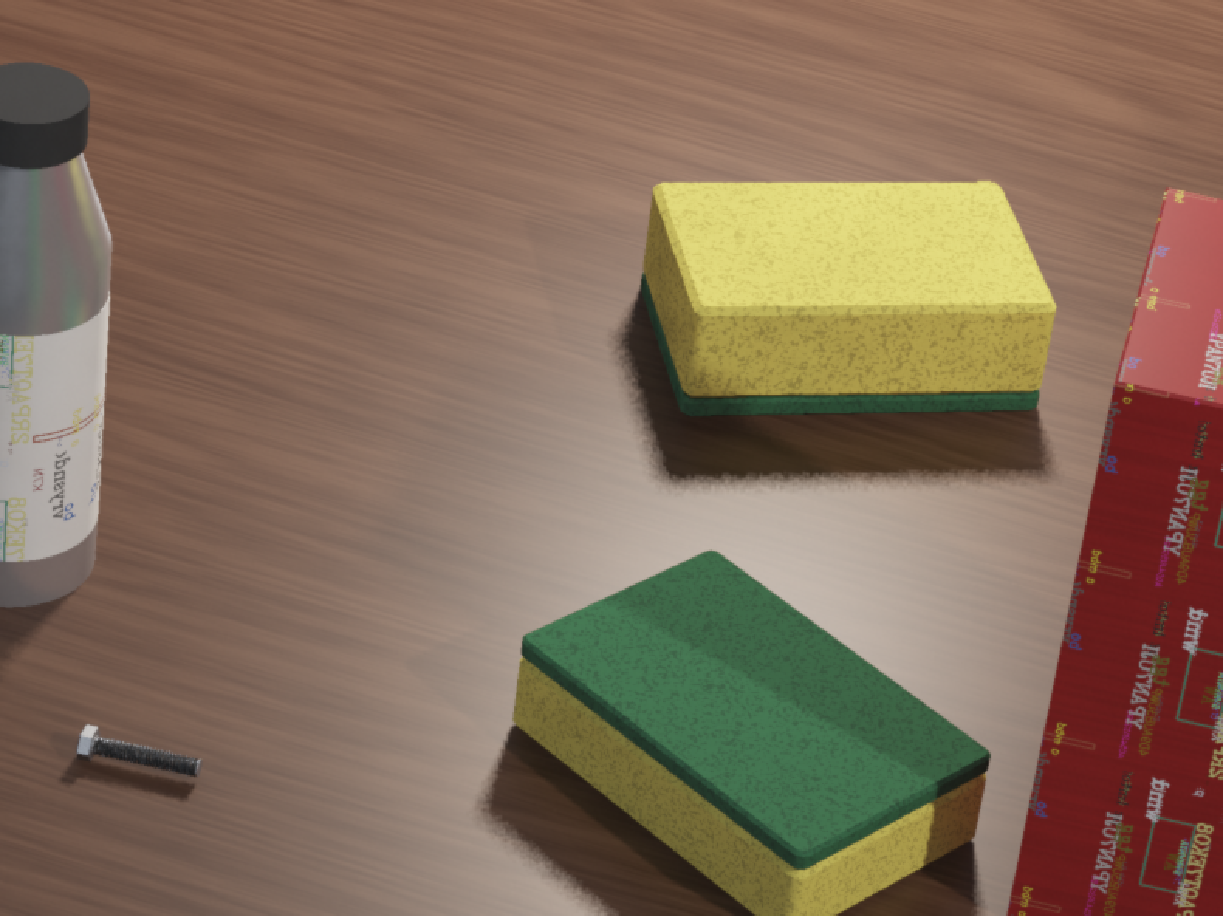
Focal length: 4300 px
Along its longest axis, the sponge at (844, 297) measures 0.123 meters.
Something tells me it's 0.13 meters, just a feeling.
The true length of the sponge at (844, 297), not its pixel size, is 0.123 meters.
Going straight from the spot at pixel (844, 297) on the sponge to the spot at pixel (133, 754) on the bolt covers 0.267 meters.
